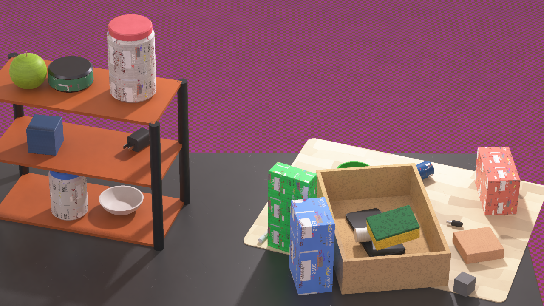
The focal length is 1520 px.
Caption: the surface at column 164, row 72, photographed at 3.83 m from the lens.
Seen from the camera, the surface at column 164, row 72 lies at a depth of 3.83 m.
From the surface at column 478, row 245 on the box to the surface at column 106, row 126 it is 1.62 m.
